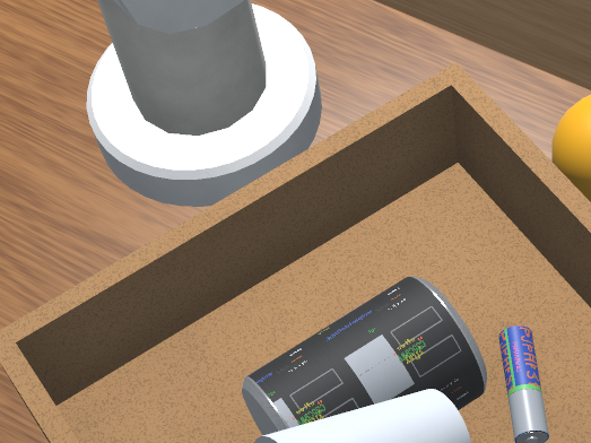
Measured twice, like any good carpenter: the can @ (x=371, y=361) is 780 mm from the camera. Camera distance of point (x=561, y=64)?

1322 mm

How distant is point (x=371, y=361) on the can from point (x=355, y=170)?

140 mm

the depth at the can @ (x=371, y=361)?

780 mm

